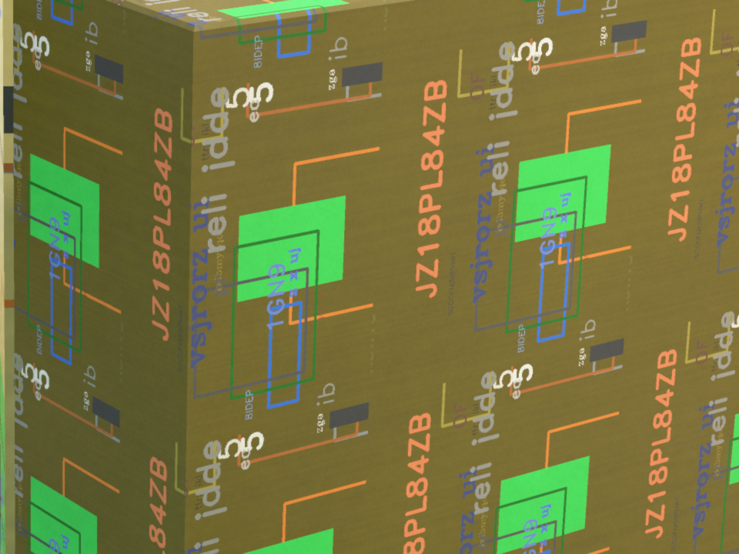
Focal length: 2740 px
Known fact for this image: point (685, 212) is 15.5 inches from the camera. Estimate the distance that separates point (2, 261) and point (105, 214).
4.3 inches

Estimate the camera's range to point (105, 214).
13.9 inches

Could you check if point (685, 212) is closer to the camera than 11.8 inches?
no

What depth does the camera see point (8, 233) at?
17.7 inches

